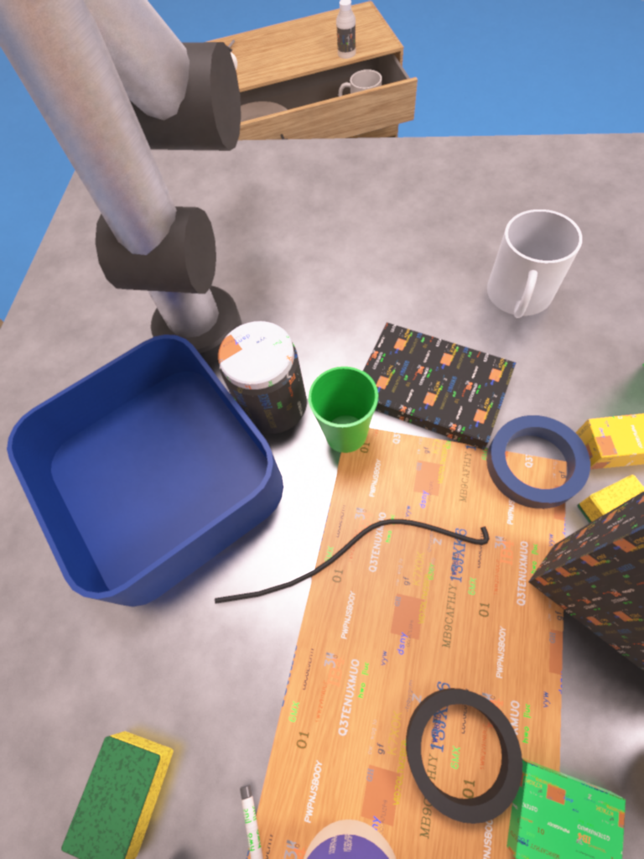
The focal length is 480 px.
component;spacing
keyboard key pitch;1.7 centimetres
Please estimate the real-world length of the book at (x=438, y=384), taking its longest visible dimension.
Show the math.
Distance from the camera ~ 59.1 cm
Edges: (368, 360), (500, 406)
Size in the image = sqrt((500 - 368)**2 + (406 - 360)**2) = 140 px
Actual size = distance from the camera * size in the image / focal length = 59.1 * 140 / 480 = 17.2 cm
